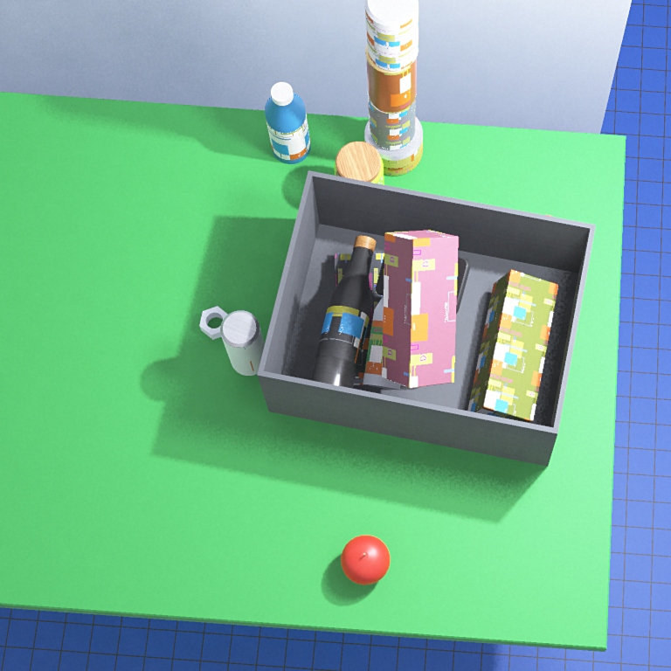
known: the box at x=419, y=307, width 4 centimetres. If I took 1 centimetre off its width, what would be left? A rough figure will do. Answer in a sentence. It works out to 3 centimetres.
